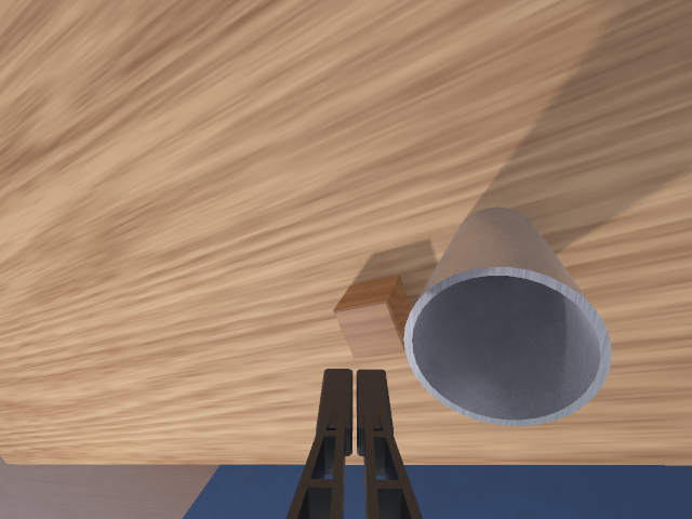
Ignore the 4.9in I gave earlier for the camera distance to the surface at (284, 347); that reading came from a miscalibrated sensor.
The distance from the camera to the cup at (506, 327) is 7.2in.
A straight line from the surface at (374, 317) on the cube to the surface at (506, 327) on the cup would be 2.8in long.
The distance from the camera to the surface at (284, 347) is 11.9in.
